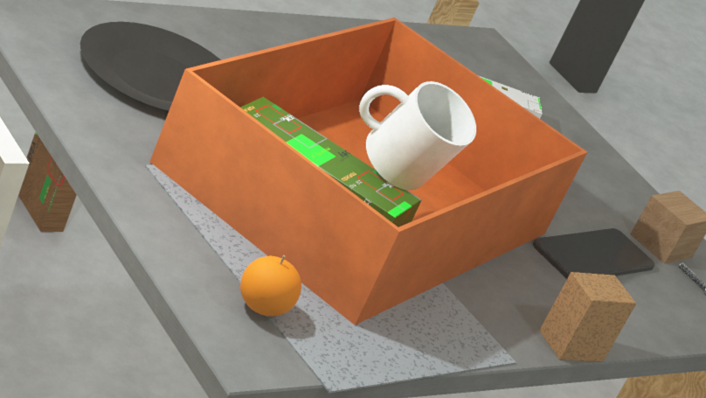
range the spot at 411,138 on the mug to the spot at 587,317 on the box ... 26 cm
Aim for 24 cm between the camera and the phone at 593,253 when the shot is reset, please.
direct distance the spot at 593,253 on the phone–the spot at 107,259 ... 141 cm
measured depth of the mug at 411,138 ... 188 cm
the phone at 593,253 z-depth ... 212 cm
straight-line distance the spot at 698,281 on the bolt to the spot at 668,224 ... 8 cm
